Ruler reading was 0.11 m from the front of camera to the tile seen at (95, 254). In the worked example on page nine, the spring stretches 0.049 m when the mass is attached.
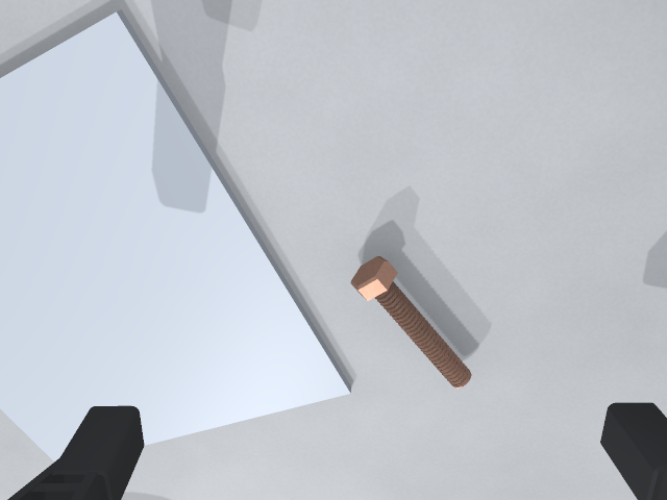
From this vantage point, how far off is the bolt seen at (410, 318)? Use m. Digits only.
0.105
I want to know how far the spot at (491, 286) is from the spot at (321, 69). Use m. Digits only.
0.049
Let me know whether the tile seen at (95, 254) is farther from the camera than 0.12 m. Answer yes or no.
No.
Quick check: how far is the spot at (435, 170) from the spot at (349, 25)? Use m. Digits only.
0.026
